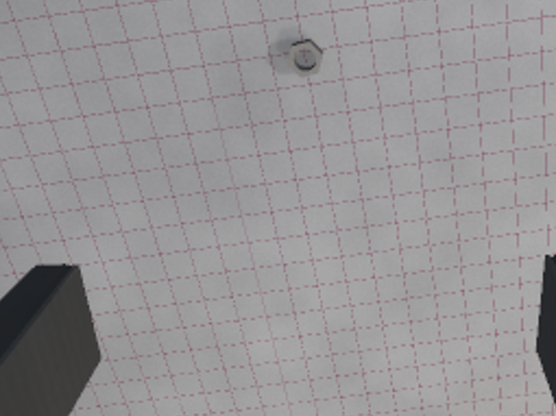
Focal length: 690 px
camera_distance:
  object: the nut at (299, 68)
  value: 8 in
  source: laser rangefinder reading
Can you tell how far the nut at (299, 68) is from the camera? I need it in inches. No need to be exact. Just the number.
8

